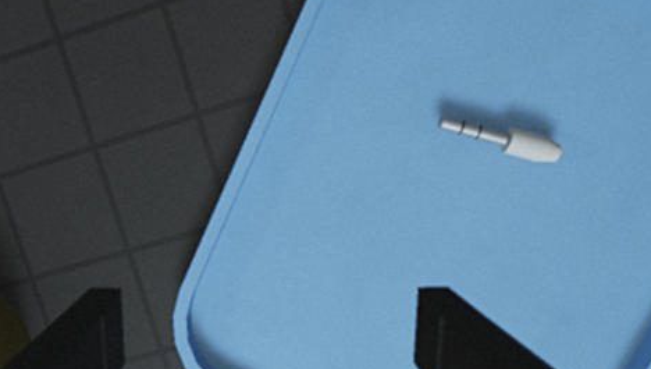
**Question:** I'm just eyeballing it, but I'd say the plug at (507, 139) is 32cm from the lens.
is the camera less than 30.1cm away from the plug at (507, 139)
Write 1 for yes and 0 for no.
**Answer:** 1

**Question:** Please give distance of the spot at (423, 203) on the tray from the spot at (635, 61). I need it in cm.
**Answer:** 10.6cm

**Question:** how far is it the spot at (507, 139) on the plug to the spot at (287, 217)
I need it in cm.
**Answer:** 10.2cm

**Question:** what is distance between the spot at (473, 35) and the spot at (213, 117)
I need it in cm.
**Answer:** 12.2cm

